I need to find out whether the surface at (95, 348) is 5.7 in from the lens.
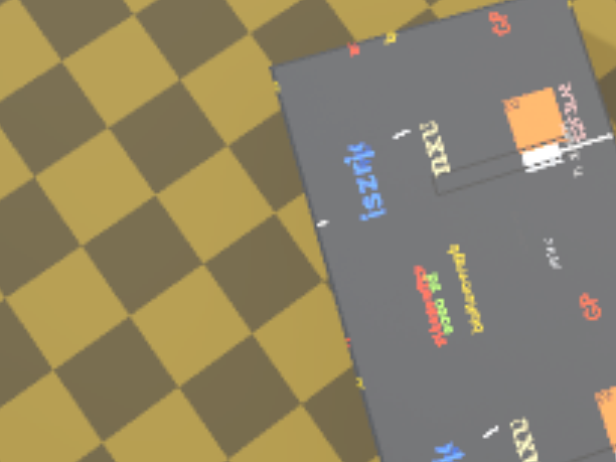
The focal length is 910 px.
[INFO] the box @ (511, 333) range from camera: 6.3 in
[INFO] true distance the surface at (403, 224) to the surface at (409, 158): 0.5 in
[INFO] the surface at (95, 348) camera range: 7.5 in
